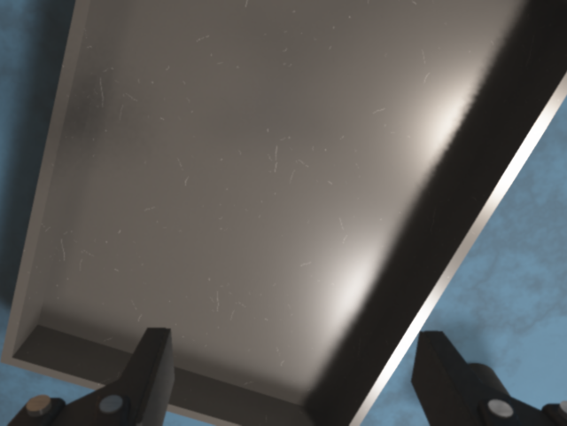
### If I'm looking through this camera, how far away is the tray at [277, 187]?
260 millimeters

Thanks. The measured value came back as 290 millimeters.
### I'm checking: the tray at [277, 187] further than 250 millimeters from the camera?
yep

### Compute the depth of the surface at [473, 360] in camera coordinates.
352 millimeters

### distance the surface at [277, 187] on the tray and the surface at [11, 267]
199 millimeters

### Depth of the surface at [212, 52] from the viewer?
258 millimeters

